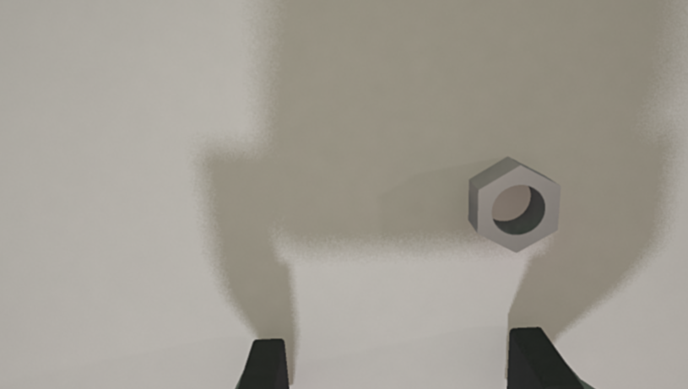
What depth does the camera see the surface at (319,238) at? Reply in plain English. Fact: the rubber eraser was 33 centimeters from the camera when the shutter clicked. The camera is separated from the surface at (319,238) by 12.9 centimeters.
